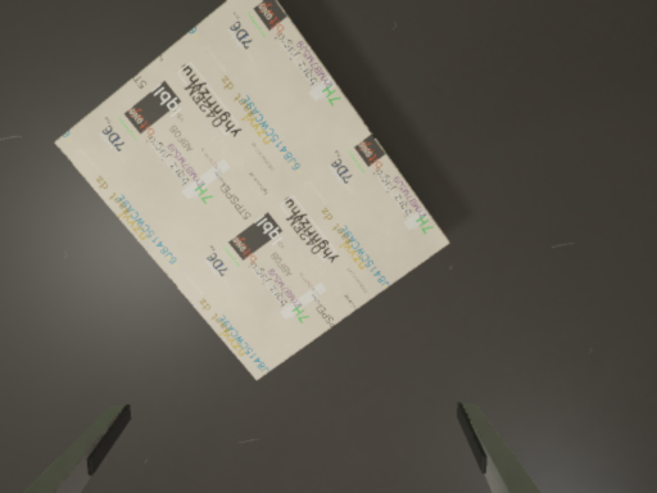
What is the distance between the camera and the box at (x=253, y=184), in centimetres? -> About 36.9 cm
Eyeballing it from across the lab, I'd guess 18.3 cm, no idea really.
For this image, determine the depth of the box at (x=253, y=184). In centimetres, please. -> About 36.9 cm
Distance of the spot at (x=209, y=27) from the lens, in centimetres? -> About 34.7 cm
